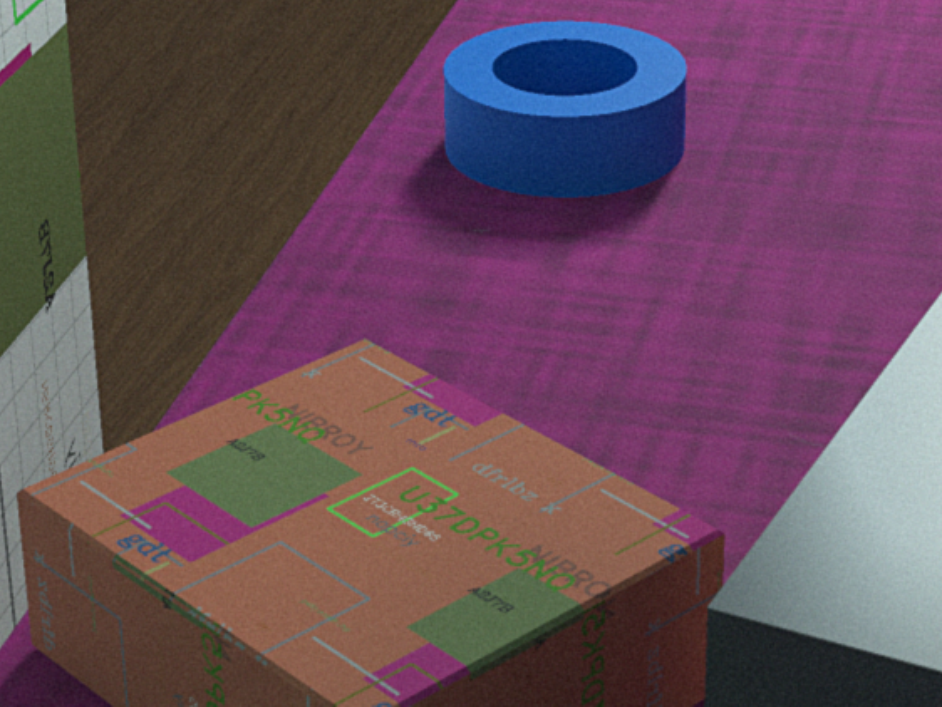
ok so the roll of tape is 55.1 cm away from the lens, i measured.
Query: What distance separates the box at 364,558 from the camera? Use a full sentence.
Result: In camera coordinates, the box at 364,558 has a depth of 38.7 cm.
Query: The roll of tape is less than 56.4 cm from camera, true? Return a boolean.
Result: true
